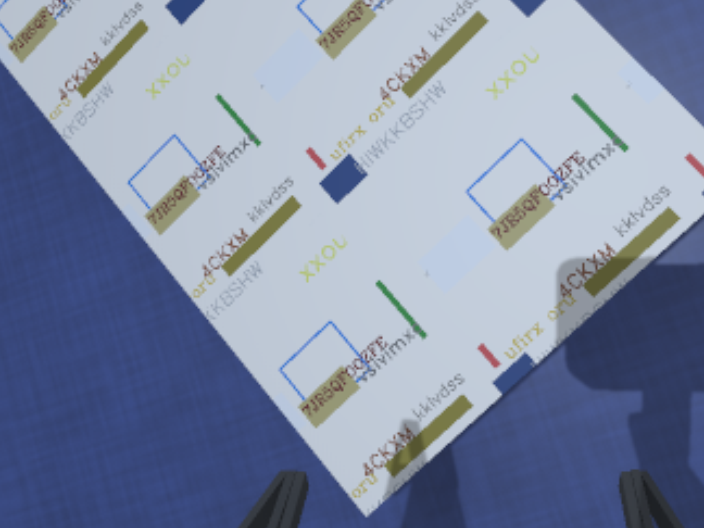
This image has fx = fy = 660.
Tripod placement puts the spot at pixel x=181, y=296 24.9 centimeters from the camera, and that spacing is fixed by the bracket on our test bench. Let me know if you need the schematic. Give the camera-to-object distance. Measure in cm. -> 24.9 centimeters.
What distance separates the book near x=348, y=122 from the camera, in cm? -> 19.4 centimeters.
